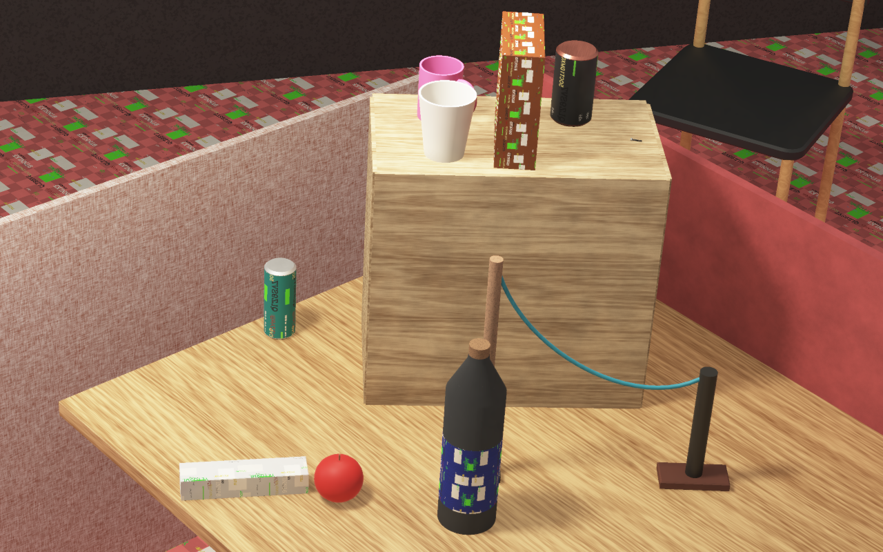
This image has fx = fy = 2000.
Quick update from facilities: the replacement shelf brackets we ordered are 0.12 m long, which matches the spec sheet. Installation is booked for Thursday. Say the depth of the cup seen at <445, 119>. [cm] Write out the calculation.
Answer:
Physical span ≈ 12.6 cm
Opposite edges: (447, 81), (447, 162)
Span in pixels = 162 - 81 = 81 px
Distance = focal length · physical span / span in pixels = 2000 · 12.6 / 81 = 311.1 cm
